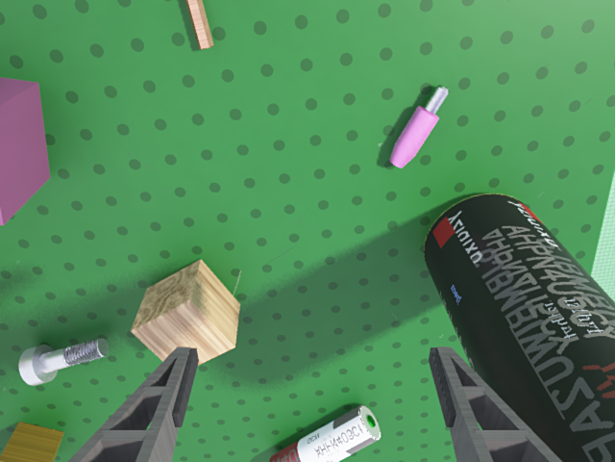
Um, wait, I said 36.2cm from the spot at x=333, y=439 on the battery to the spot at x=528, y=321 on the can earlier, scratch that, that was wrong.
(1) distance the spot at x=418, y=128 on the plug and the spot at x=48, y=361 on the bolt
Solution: 20.9cm
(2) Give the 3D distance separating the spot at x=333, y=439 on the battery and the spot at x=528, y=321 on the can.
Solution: 16.7cm
